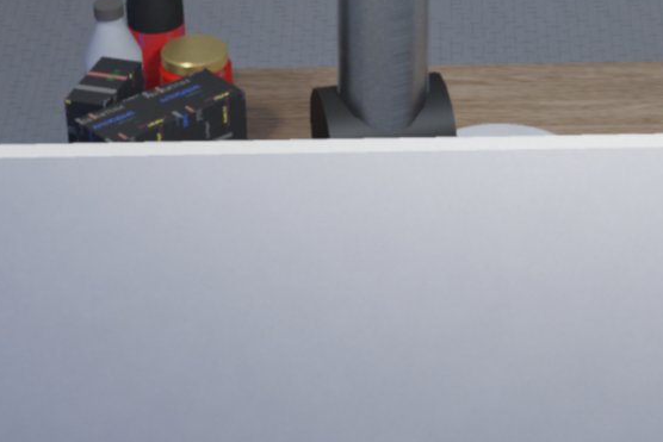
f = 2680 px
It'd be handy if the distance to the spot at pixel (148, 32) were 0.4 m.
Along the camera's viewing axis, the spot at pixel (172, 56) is 2.7 m out.
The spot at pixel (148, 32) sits 2.8 m from the camera.
